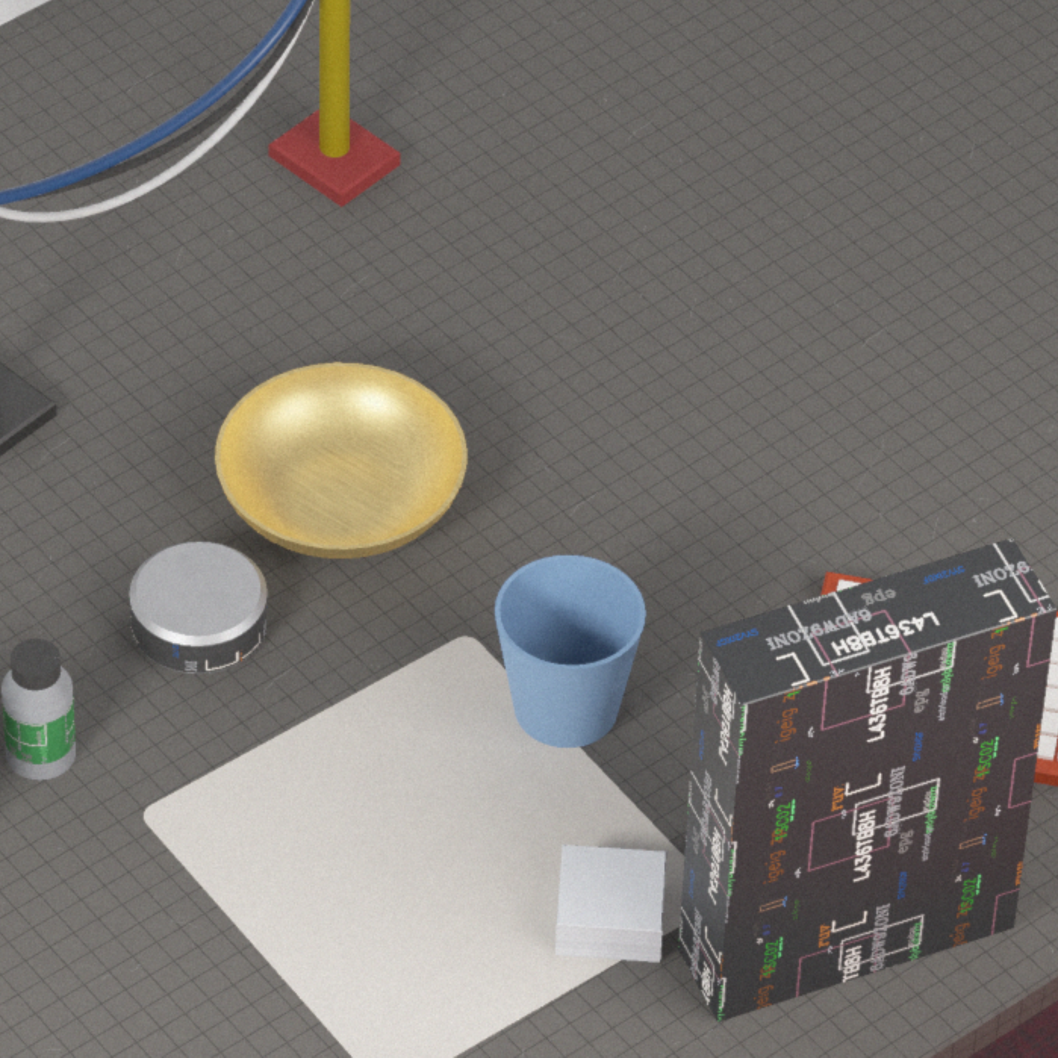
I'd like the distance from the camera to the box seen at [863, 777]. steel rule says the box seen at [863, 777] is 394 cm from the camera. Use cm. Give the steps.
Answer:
Distance from the camera = 394.0 cm, as given
There's nothing to calculate: the depth is 394.0 cm.
